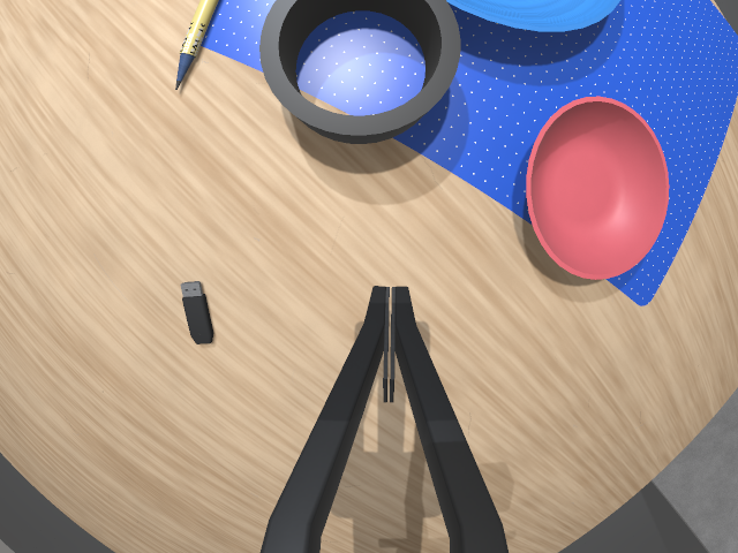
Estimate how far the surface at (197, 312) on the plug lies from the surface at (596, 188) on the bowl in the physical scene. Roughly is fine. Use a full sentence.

The Euclidean distance from the surface at (596, 188) on the bowl to the surface at (197, 312) on the plug measures 11 inches.

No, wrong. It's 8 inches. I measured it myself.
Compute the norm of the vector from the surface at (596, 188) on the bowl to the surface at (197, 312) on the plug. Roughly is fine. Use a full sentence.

Measured in 3D, the distance from the surface at (596, 188) on the bowl to the surface at (197, 312) on the plug is 8 inches.

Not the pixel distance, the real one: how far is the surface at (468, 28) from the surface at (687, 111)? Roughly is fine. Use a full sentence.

From the surface at (468, 28) to the surface at (687, 111) it is 6 inches.

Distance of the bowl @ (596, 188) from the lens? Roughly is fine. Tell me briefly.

Measured from the camera, the bowl @ (596, 188) is 6 inches away.

